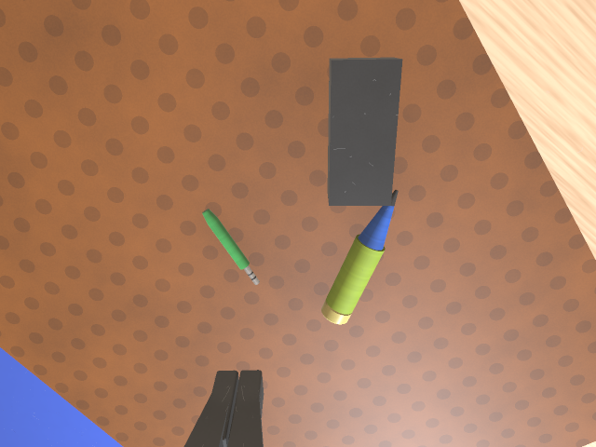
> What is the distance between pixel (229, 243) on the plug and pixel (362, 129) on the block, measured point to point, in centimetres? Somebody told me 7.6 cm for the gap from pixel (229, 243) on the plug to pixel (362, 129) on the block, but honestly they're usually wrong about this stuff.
approximately 9.8 cm
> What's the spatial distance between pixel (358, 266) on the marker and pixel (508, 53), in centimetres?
approximately 13 cm
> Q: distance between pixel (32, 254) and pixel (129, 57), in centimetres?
approximately 13.5 cm
